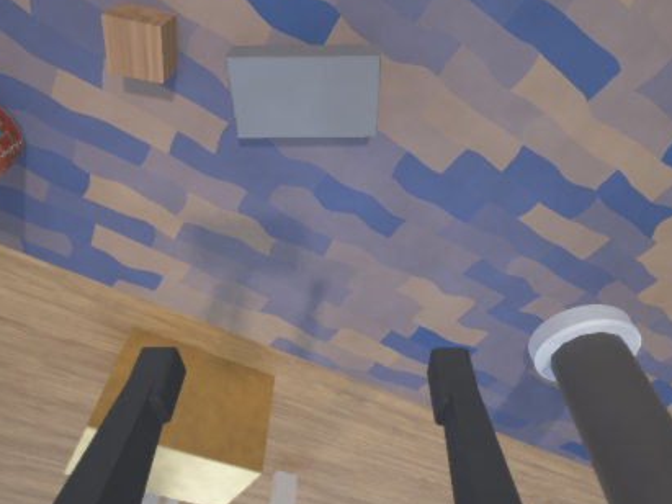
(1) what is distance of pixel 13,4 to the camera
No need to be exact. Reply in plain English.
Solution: The camera is 9 inches from pixel 13,4.
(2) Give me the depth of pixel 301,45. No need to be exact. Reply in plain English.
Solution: Somewhere near 10 inches.
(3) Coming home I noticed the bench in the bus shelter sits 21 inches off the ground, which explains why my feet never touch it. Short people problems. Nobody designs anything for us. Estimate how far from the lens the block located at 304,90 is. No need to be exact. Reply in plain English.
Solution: About 10 inches from the camera.
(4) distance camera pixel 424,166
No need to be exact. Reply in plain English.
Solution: About 12 inches.
